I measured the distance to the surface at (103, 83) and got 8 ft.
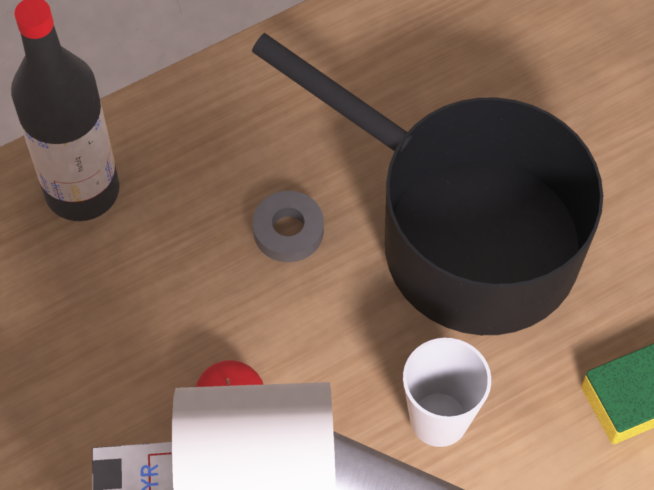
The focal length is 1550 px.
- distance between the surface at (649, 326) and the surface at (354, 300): 1 ft
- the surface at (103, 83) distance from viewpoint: 8 ft
